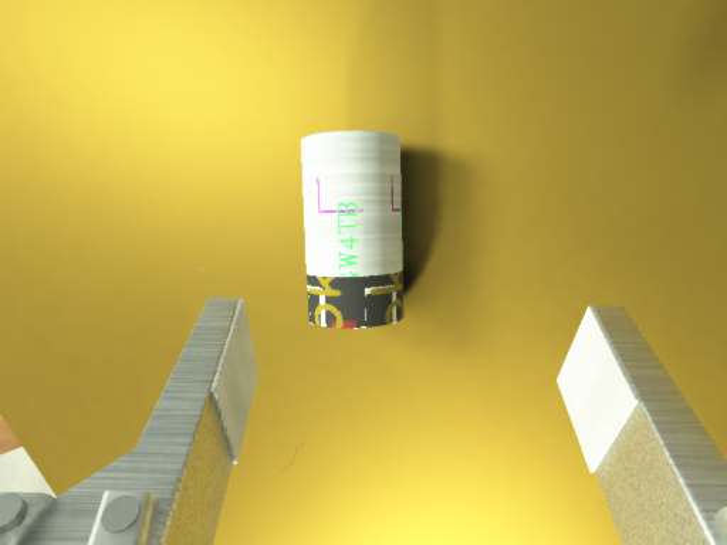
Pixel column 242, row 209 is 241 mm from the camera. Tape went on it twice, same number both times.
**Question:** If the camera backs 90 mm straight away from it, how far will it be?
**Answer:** 331 mm

